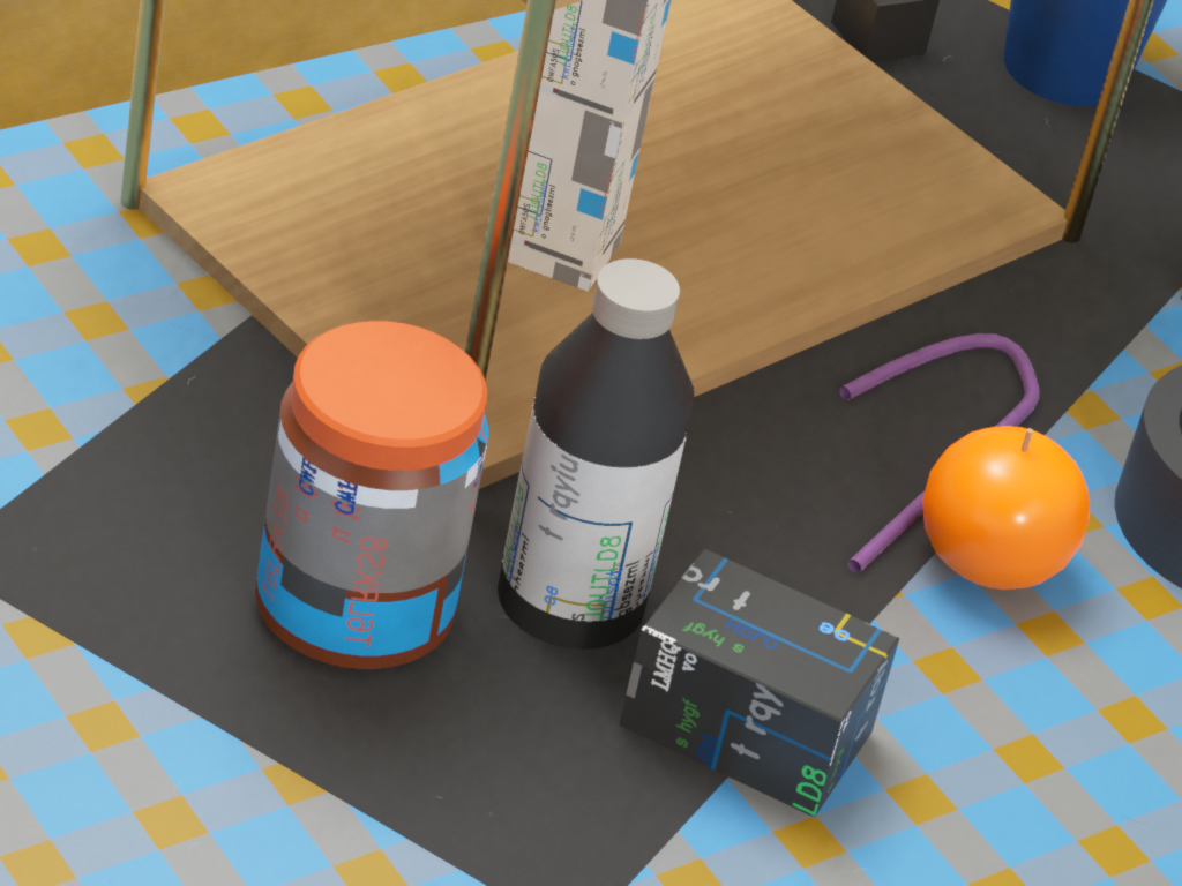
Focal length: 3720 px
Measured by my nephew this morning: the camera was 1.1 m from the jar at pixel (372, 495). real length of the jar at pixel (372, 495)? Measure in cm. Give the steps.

Distance = 110.0 cm (given)
Endpoints: (350, 667), (398, 323)
Size in pixels = √((398 - 350)² + (667 - 323)²) = 347 px
Actual size = distance · size in pixels / focal length = 110.0 · 347 / 3720 = 10.3 cm
